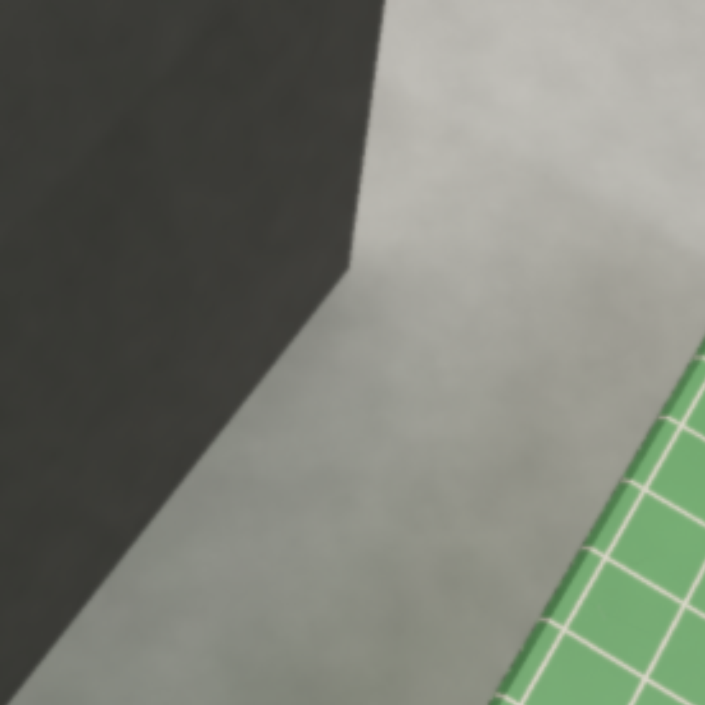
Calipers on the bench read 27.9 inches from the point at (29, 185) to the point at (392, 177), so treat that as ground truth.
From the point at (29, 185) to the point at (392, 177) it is 27.9 inches.
